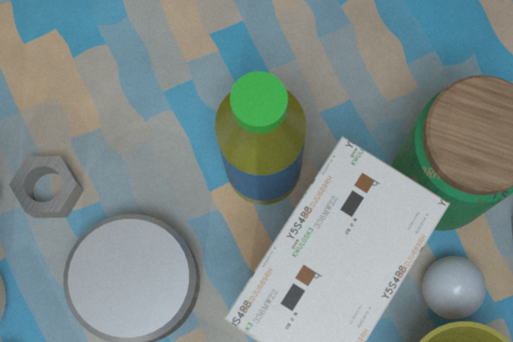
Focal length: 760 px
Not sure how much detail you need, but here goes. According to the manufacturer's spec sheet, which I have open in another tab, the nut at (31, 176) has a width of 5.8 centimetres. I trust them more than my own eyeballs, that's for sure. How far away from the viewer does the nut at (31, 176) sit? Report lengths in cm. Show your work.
True size ≈ 5.8 cm (given)
Endpoints: (18, 169), (75, 204)
Apparent size = √((75 - 18)² + (204 - 169)²) = 67 px
Depth = focal length · true size / apparent size = 760 · 5.8 / 67 = 65.8 cm
